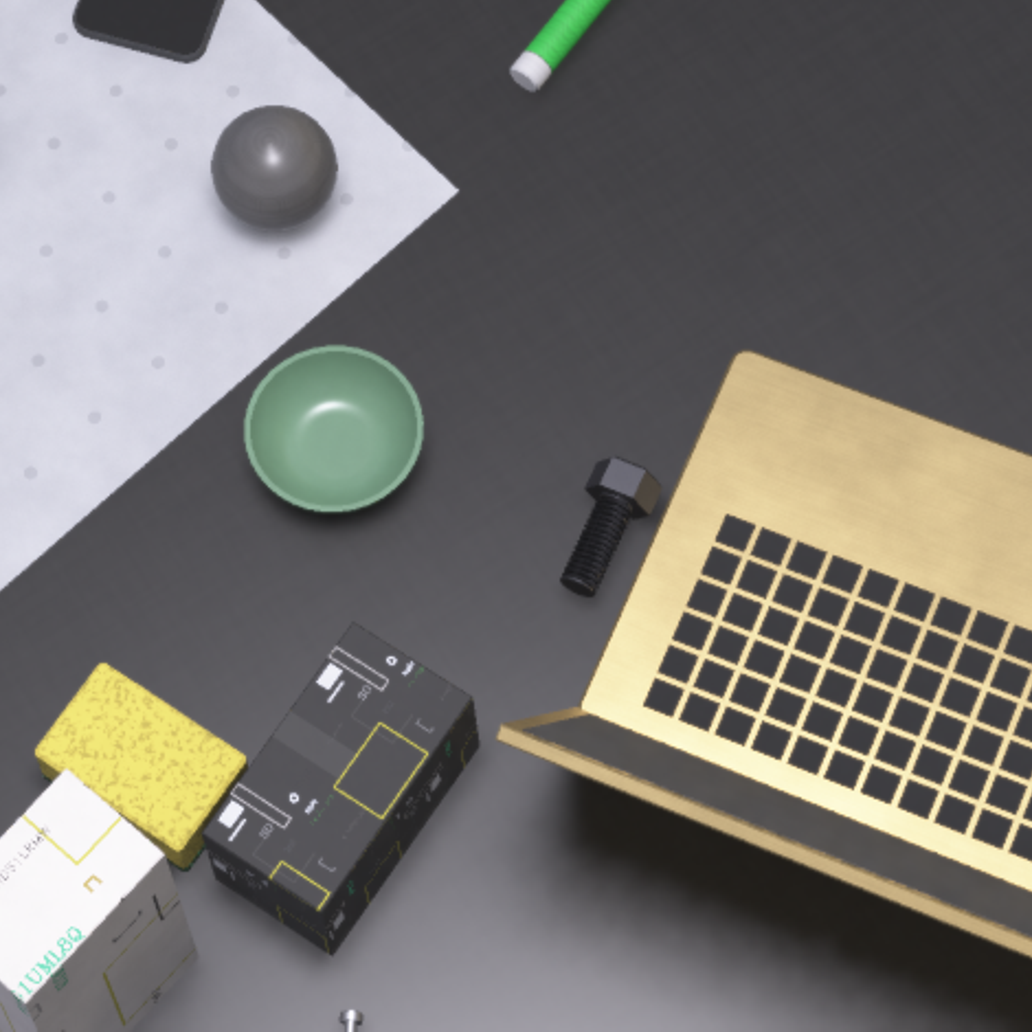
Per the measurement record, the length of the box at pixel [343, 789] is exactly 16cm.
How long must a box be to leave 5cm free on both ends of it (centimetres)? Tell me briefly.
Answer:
That comes to 26cm.
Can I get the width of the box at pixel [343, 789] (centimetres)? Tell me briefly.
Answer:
10cm wide.
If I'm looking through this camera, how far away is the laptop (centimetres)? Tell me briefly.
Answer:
Depth: 275cm.
